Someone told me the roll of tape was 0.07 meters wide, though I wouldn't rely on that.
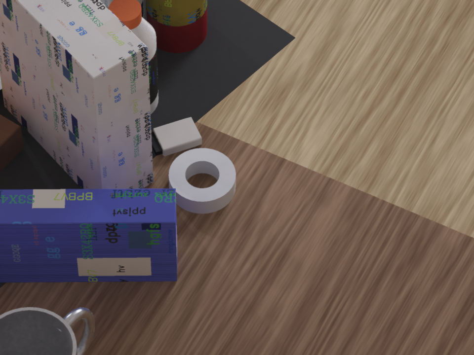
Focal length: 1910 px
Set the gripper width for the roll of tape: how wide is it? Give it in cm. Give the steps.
Distance from the camera ~ 177.3 cm
Edge pixels: (169, 180), (235, 180)
Size in the image = 235 - 169 = 66 px
Actual size = distance from the camera * size in the image / focal length = 177.3 * 66 / 1910 = 6.1 cm
